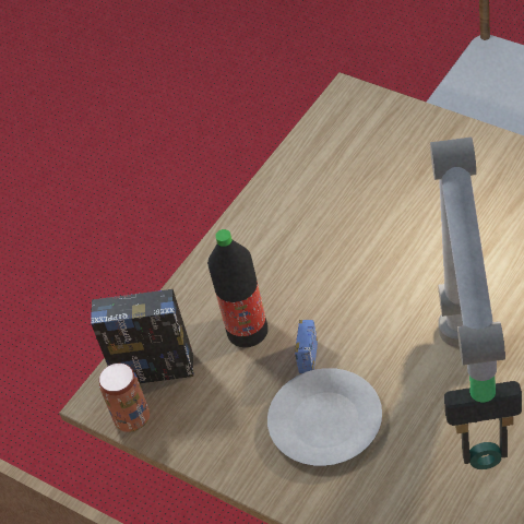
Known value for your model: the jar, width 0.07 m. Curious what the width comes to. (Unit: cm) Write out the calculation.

Real size ≈ 7.0 cm (your figure)
Answer: 7.0 cm
